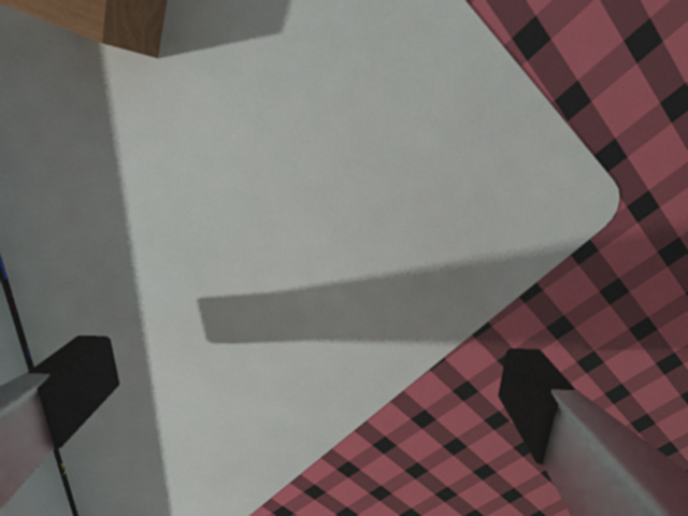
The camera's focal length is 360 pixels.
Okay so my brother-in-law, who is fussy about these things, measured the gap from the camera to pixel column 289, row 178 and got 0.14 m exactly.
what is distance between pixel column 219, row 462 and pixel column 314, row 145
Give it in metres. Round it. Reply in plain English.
Straight line: 0.18 m.
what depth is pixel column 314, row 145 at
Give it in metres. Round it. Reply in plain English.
The camera is 0.14 m from pixel column 314, row 145.
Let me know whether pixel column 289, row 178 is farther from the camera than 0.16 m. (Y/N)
N
